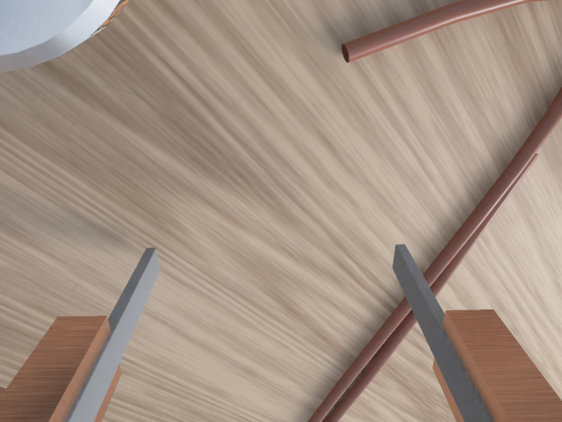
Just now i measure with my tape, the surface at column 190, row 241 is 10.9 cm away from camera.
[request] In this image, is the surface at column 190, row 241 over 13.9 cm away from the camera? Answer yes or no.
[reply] No
